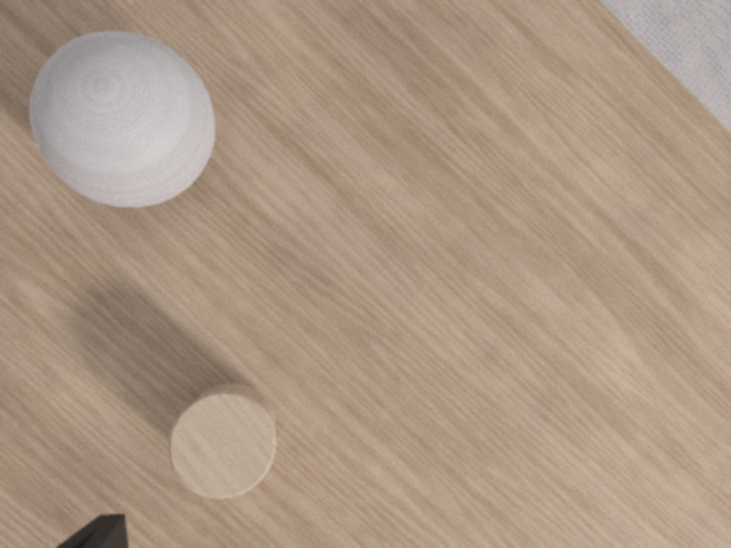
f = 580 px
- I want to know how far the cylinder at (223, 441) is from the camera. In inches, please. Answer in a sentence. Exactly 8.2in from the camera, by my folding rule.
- The cylinder at (223, 441) is at a depth of 8.2in.
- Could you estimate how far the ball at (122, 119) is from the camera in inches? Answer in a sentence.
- The depth of the ball at (122, 119) is 7.5in.
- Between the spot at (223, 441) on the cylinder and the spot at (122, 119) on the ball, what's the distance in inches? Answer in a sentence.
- The vector from the spot at (223, 441) on the cylinder to the spot at (122, 119) on the ball has a length of 4.6in.
